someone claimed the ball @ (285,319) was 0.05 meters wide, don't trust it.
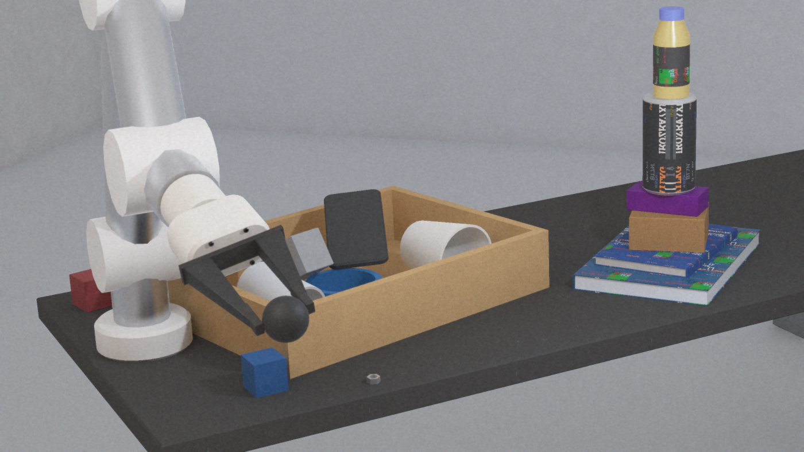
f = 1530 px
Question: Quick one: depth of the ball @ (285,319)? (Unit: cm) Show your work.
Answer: True size: about 3.9 cm
Edge pixels: (264, 326), (308, 311)
Size in pixels = sqrt((308 - 264)^2 + (326 - 311)^2) = 46 px
Depth = focal length * true size / size in pixels = 1530 * 3.9 / 46 = 129.7 cm
